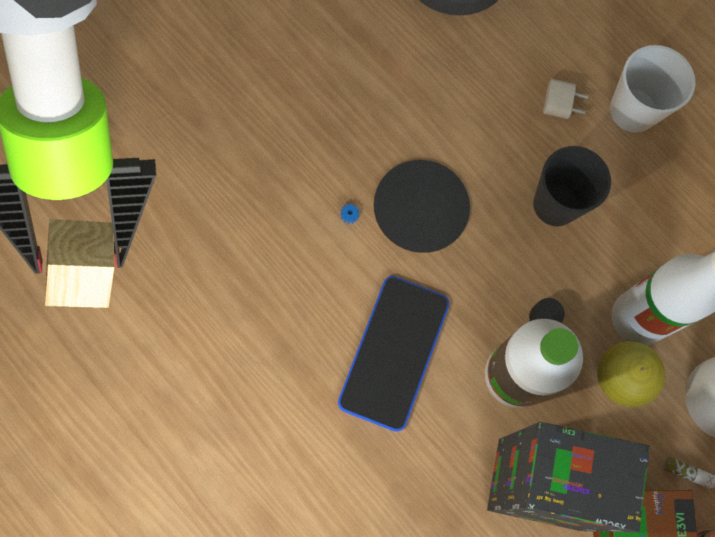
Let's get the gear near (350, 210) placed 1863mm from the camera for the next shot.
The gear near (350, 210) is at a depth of 997mm.
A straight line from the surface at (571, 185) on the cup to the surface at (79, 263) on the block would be 539mm long.
